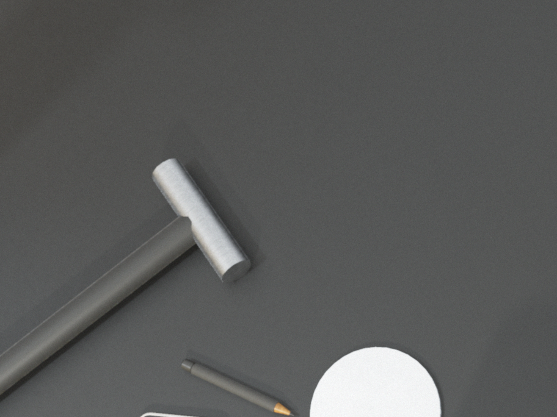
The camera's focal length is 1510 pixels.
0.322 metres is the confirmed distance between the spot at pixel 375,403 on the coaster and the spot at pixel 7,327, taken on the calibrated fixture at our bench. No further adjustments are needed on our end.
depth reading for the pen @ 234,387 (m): 1.151
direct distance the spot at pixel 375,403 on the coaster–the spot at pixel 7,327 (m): 0.322
